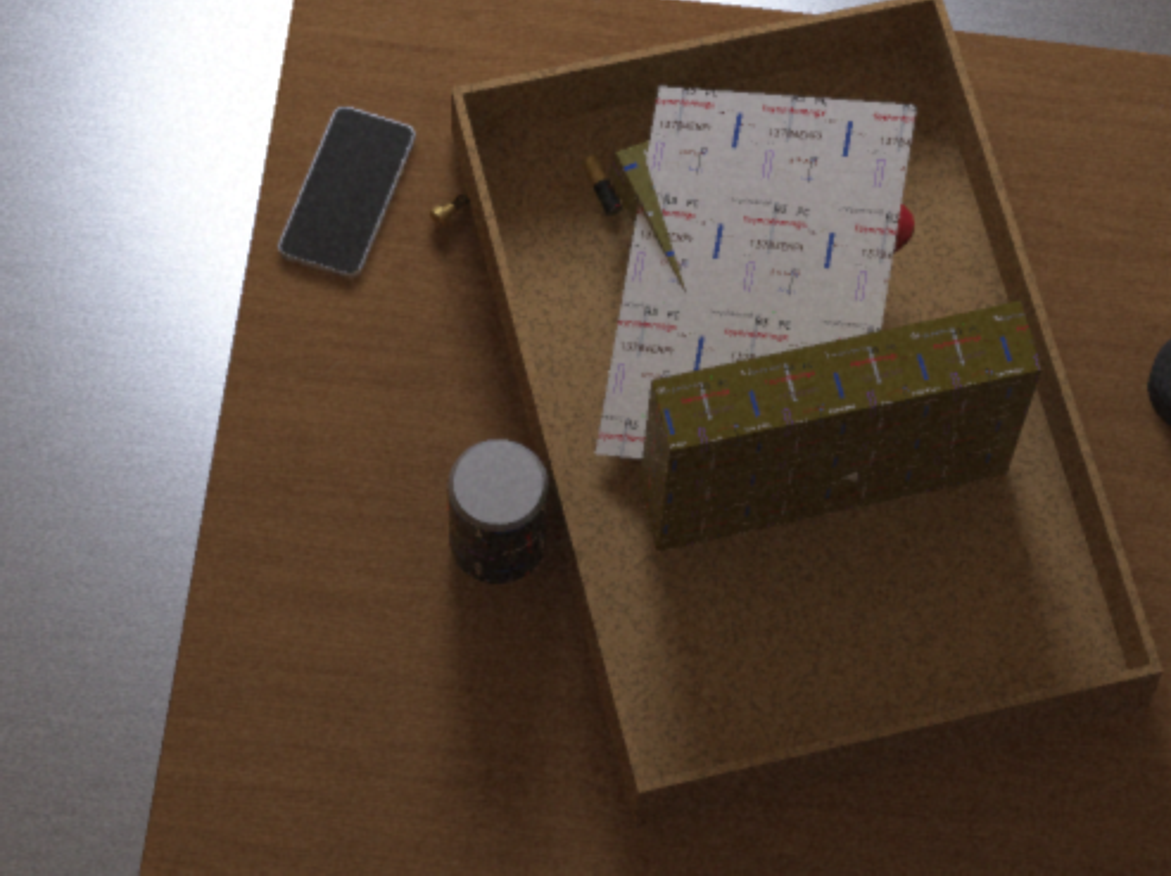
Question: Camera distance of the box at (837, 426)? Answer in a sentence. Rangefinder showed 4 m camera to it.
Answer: The box at (837, 426) has a depth from the camera of 4 m.

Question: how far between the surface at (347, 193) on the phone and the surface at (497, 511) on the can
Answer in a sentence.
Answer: A straight line from the surface at (347, 193) on the phone to the surface at (497, 511) on the can would be 0.47 m long.

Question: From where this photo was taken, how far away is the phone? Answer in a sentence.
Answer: Along the camera's viewing axis, the phone is 4.34 m out.

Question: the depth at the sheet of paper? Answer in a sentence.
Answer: The sheet of paper sits 4.23 m from the camera.

